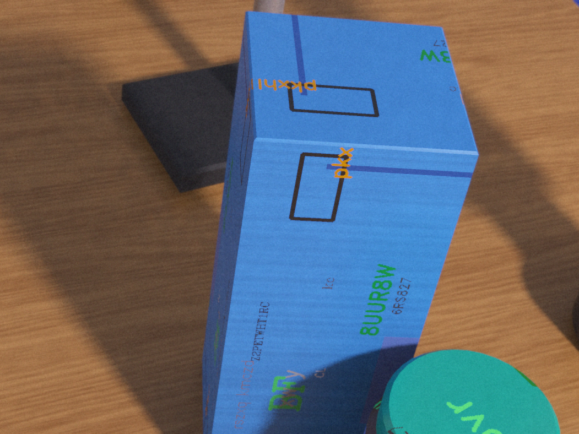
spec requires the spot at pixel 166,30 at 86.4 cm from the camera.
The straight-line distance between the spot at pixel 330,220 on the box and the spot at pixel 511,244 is 26.4 cm.
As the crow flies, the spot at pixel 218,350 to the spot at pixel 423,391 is 8.8 cm.
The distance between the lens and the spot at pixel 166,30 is 71.1 cm.
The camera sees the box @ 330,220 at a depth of 36.8 cm.
